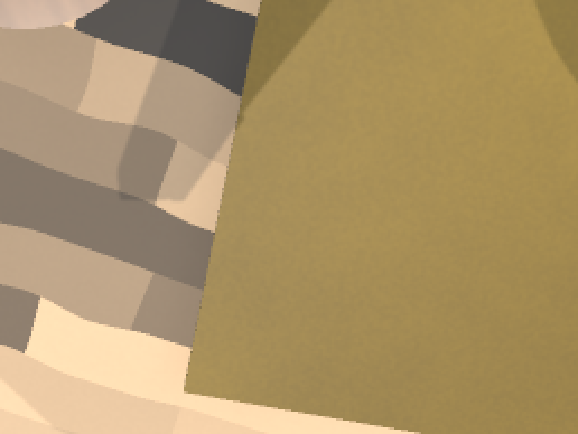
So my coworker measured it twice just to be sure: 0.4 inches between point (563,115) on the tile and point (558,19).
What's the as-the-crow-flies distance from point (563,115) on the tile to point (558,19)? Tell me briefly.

The vector from point (563,115) on the tile to point (558,19) has a length of 0.4 inches.

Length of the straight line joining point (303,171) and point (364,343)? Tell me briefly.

From point (303,171) to point (364,343) it is 0.9 inches.

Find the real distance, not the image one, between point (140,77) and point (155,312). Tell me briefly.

From point (140,77) to point (155,312) it is 1.1 inches.

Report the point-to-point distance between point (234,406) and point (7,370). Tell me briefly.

Straight-line distance, point (234,406) to point (7,370): 1 inch.

